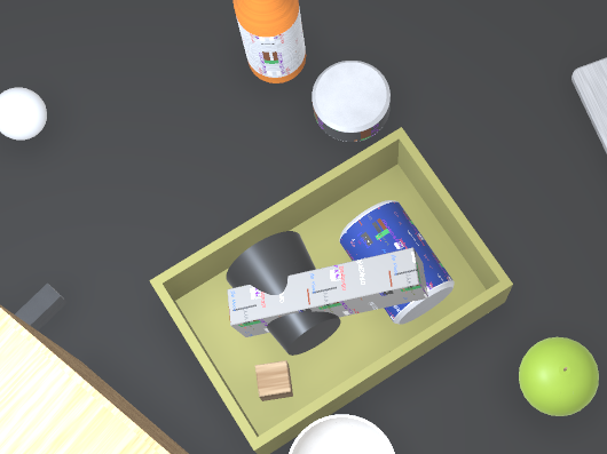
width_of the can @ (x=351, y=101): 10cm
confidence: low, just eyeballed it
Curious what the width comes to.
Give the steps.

Distance ≈ 117.8 cm
Opposite edges: (313, 101), (389, 101)
Apparent size = 389 - 313 = 76 px
Focal length ≈ 1090 px
Real size = distance × apparent size / focal length = 117.8 × 76 / 1090 = 8.2 cm
